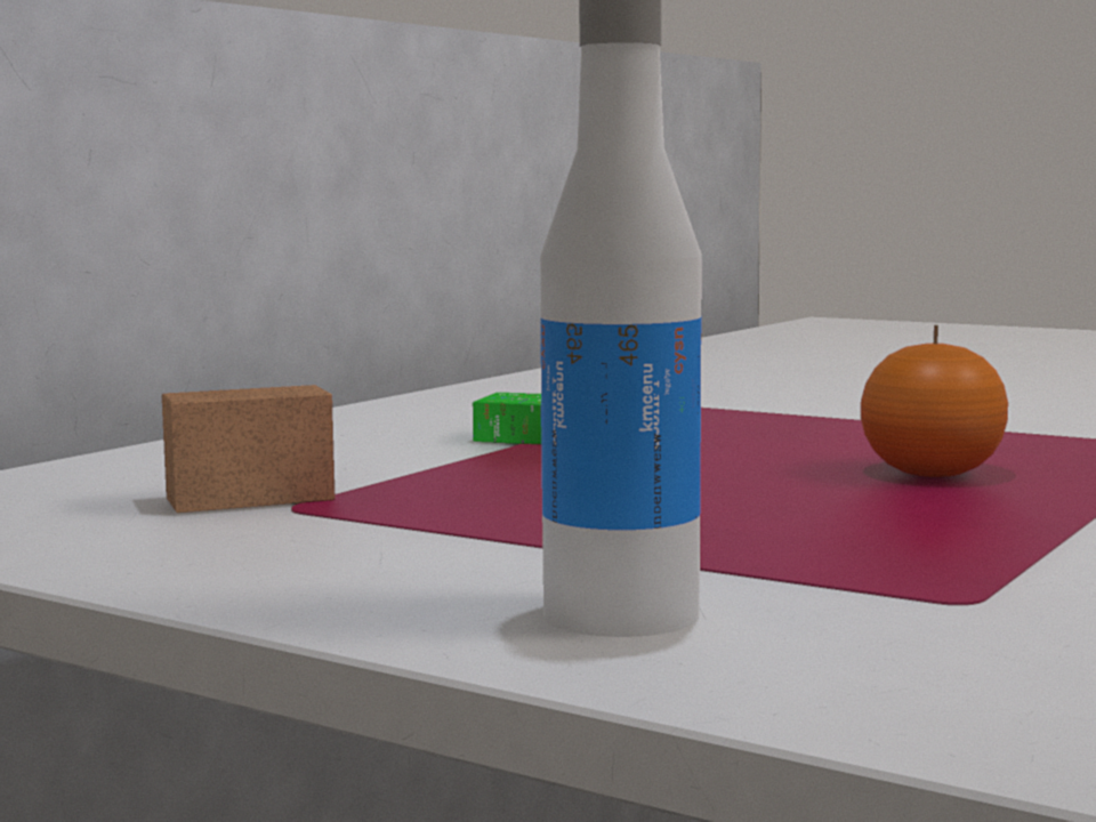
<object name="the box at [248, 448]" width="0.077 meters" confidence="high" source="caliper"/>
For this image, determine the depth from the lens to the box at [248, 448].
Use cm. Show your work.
Physical size = 7.7 cm (from the question)
Edges: (245, 388), (252, 506)
Size in the image = √((252 - 245)² + (506 - 388)²) = 118 px
Focal length ≈ 1600 px
Distance from the camera = focal length × physical size / size in the image = 1600 × 7.7 / 118 = 104.4 cm
